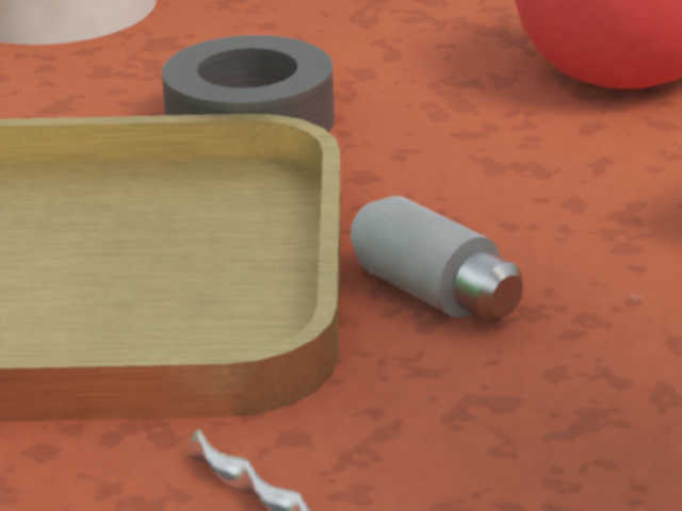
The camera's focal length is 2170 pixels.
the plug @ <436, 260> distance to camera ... 571 mm
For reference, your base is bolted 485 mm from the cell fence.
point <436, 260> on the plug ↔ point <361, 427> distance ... 58 mm
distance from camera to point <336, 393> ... 549 mm
